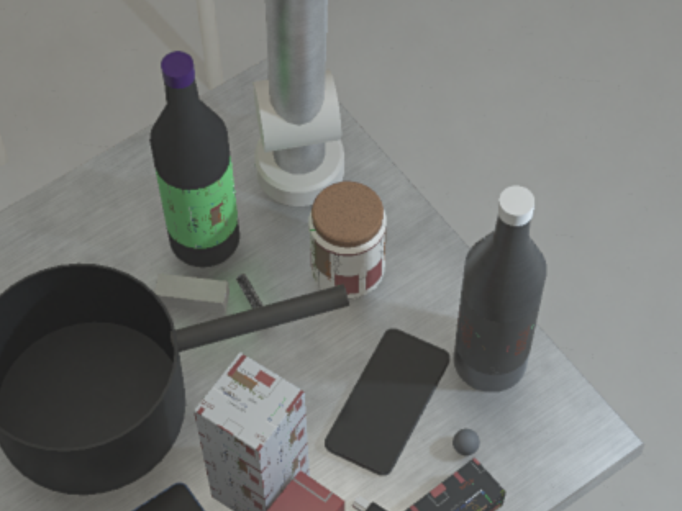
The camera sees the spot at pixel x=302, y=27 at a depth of 1.4m.
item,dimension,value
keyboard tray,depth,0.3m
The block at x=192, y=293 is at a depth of 1.6m.
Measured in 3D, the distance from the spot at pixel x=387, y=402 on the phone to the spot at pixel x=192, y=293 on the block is 0.2m.
